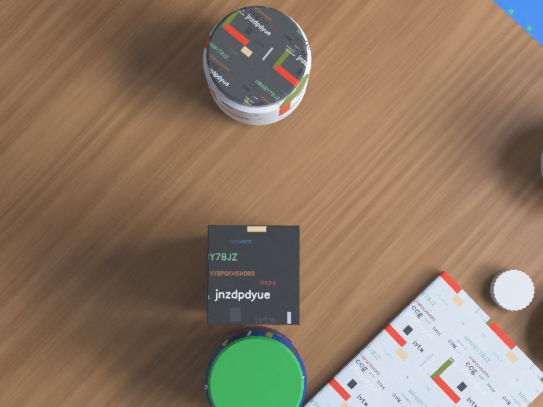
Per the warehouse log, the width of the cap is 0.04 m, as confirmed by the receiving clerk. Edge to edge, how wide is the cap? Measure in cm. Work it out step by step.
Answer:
True size ≈ 4.0 cm (given)
Answer: 4.0 cm
